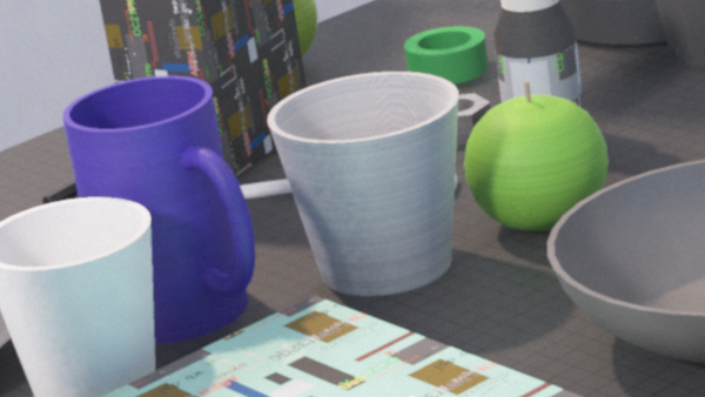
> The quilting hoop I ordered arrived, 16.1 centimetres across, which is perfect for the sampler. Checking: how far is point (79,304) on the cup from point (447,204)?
The 3D distance between point (79,304) on the cup and point (447,204) comes to 19.7 centimetres.
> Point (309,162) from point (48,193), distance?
Point (309,162) and point (48,193) are 24.2 centimetres apart.
